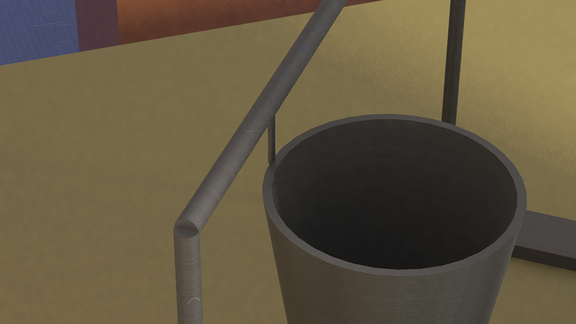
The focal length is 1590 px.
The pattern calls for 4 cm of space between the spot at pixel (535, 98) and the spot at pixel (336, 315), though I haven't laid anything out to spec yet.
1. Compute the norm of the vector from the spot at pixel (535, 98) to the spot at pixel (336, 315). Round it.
48 cm.
